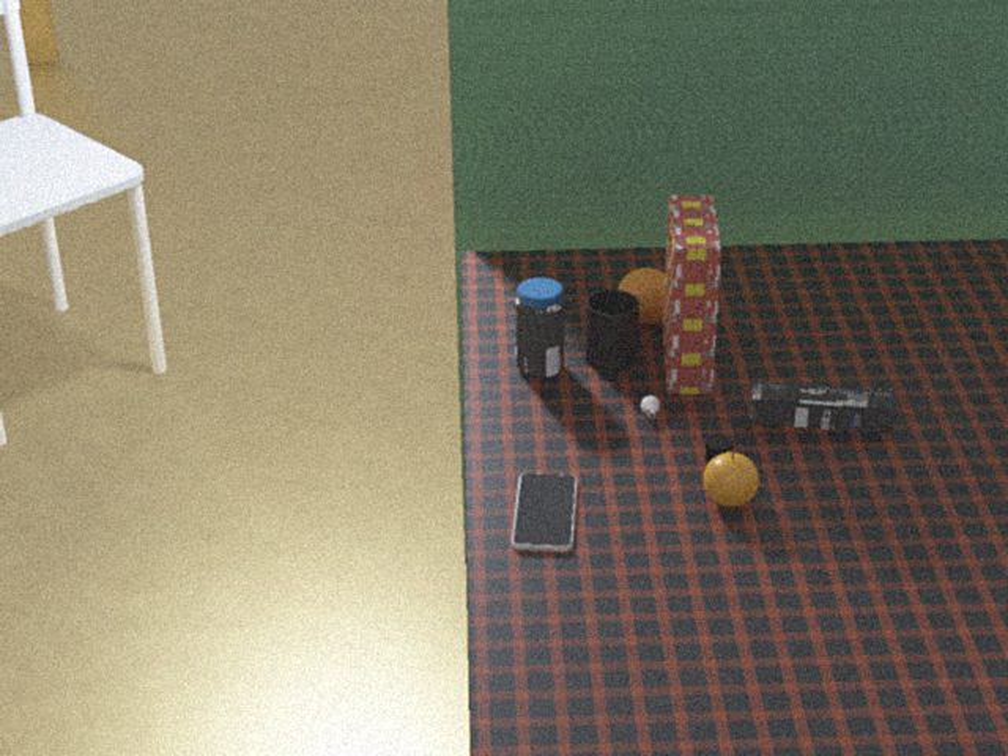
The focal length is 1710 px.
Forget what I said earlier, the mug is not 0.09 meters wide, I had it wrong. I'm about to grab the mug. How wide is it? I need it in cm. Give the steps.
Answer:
Distance ≈ 230.7 cm
Edge pixels: (586, 331), (638, 331)
Apparent span = 638 − 586 = 52 px
True span = distance × apparent span / focal length = 230.7 × 52 / 1710 = 7.0 cm
